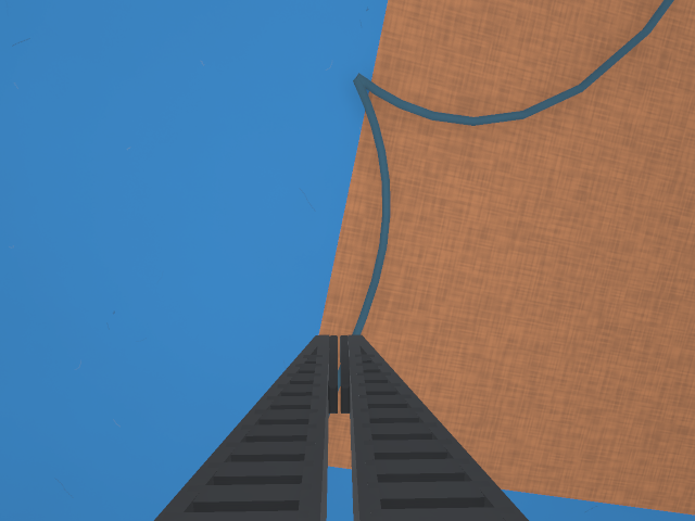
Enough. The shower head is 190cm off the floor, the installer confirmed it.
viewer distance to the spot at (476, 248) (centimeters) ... 23.8
